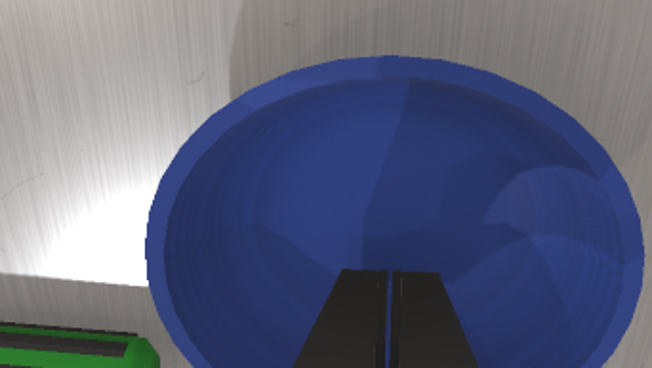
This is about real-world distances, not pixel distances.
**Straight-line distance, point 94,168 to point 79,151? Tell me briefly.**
Around 0.4 centimeters, point to point.

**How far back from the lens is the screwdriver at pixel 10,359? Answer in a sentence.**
It's 15.4 centimeters away.

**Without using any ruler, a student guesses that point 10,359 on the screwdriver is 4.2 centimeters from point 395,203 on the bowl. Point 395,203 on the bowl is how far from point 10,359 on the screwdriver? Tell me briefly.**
Around 8.1 centimeters.

